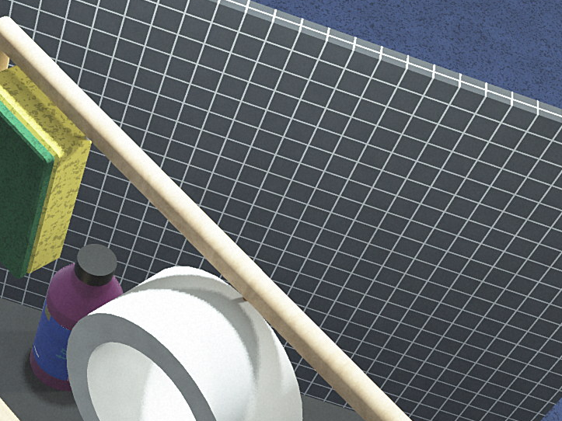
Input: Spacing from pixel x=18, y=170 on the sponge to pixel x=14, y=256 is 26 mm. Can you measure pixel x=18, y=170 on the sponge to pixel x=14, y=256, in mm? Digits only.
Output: 26
